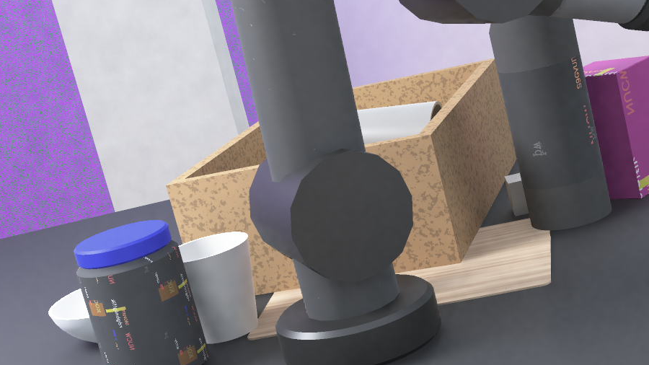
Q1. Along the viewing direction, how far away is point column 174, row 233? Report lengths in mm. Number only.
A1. 1560

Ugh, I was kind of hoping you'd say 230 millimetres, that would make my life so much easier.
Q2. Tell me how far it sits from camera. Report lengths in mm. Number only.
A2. 1560

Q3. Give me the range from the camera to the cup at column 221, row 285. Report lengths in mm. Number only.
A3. 1070

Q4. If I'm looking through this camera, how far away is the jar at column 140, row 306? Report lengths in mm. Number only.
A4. 996

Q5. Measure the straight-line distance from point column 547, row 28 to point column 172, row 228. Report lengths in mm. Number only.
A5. 641

